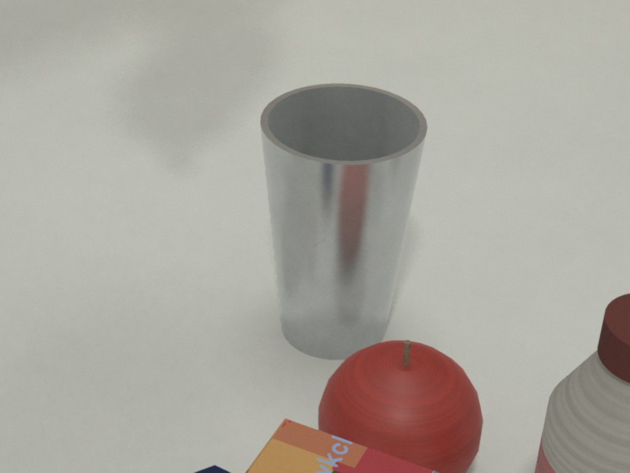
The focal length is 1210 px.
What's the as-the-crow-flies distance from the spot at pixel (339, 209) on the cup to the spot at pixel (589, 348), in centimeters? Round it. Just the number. 15
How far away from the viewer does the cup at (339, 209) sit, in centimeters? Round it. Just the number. 48
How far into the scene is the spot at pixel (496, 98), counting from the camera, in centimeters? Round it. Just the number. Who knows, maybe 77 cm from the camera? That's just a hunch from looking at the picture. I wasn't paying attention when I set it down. 75
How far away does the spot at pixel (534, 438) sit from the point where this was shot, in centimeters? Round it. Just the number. 50
